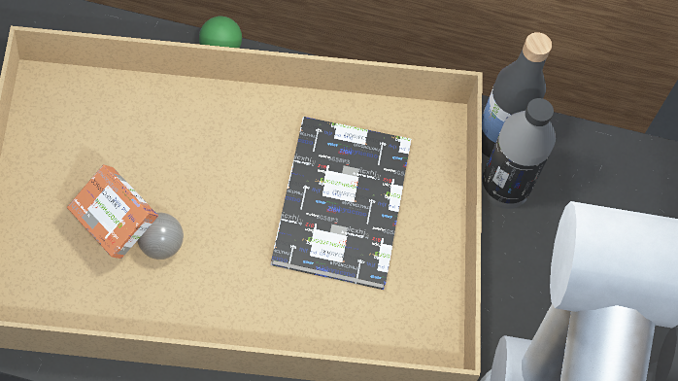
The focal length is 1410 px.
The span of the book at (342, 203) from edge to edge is 14 centimeters.
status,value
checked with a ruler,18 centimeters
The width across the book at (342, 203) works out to 18 centimeters.
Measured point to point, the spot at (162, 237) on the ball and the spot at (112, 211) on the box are 9 centimeters apart.
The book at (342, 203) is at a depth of 225 centimeters.
